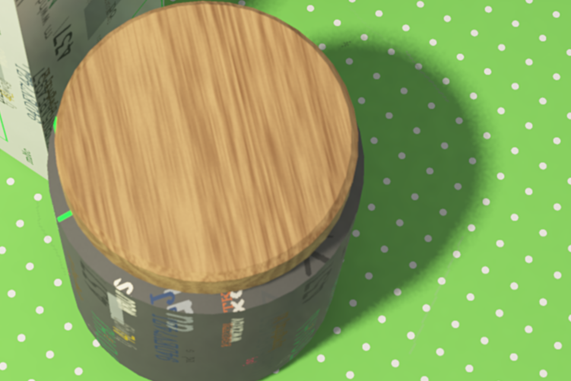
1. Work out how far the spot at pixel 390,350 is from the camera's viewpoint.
533 mm
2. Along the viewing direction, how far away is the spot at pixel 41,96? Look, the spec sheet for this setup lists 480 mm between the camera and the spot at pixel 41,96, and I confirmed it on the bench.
480 mm
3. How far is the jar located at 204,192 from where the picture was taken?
425 mm
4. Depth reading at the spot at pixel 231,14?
443 mm
